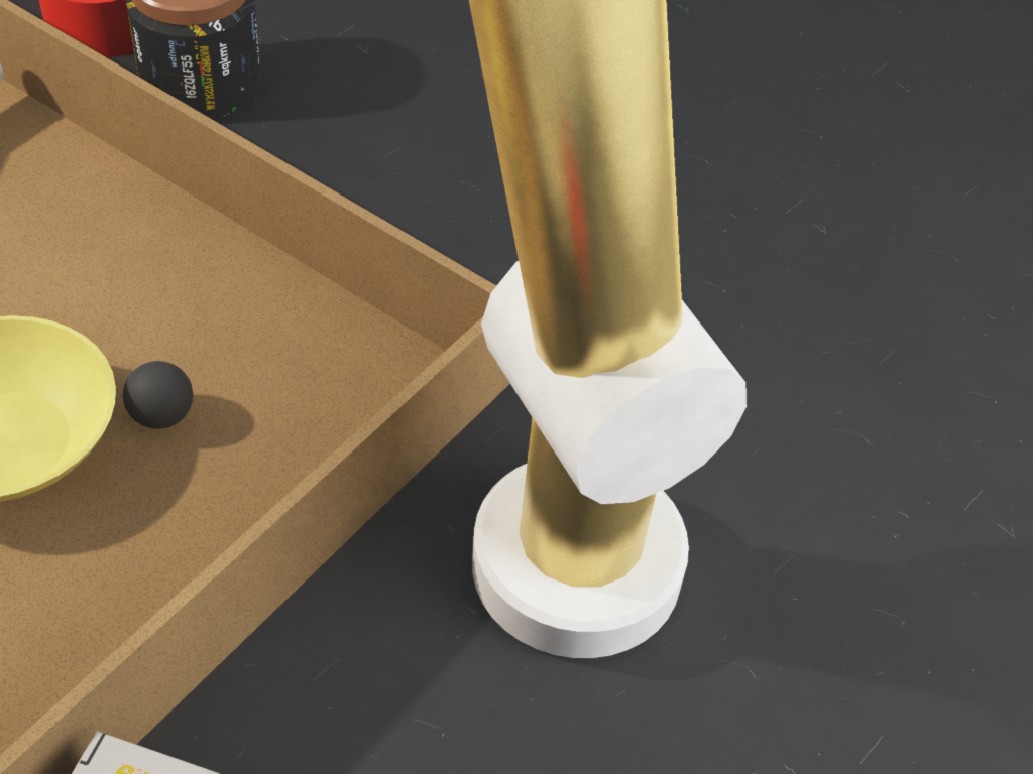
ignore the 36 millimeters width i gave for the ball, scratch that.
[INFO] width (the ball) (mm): 38
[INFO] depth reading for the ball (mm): 836
